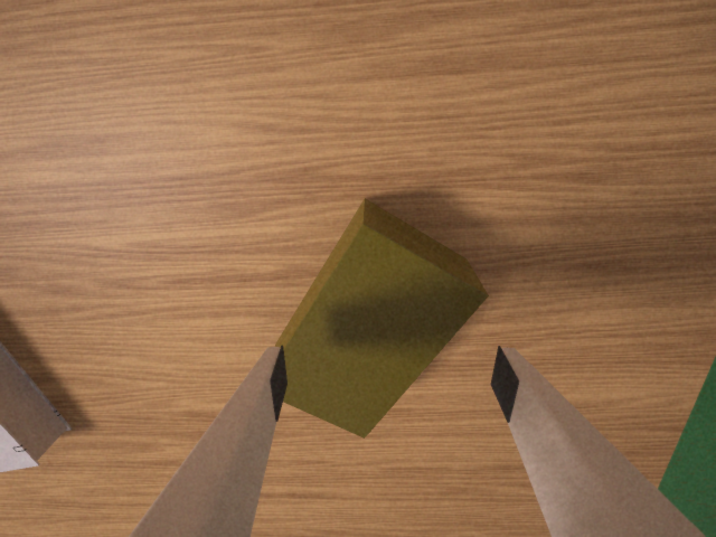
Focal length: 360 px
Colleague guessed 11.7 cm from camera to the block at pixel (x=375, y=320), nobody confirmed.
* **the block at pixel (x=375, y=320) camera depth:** 14.7 cm
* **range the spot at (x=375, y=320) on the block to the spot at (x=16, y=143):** 17.4 cm
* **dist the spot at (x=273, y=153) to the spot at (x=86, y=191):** 9 cm
